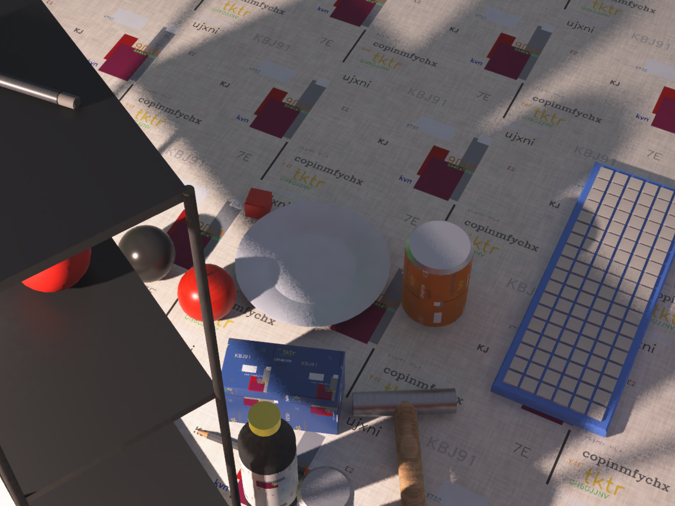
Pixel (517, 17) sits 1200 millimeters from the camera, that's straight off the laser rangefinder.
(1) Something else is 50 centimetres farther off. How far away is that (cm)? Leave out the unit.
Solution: 170
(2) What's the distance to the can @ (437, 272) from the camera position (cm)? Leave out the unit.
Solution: 91.7
